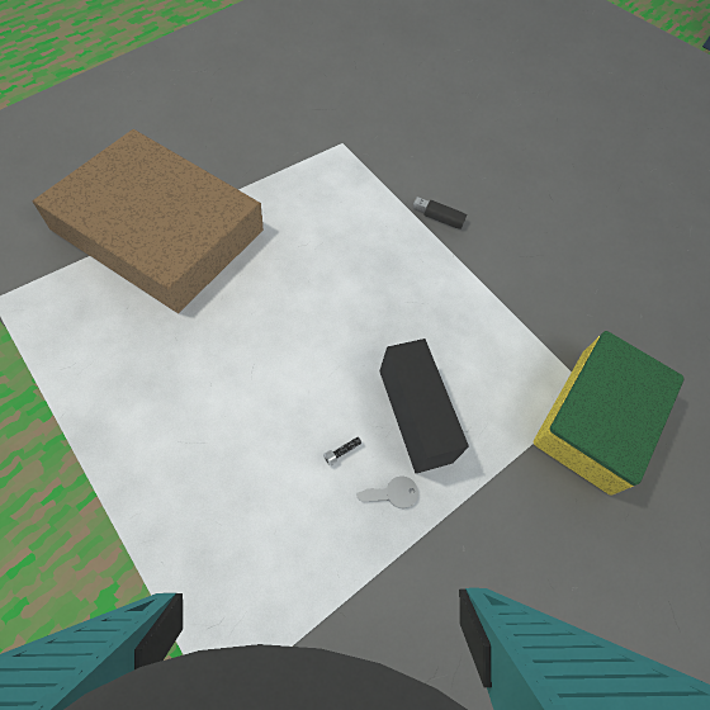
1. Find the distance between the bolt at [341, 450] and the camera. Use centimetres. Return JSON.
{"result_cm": 33.6}
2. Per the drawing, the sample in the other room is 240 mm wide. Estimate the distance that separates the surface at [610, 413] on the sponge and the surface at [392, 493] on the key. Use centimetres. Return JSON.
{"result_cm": 15.3}
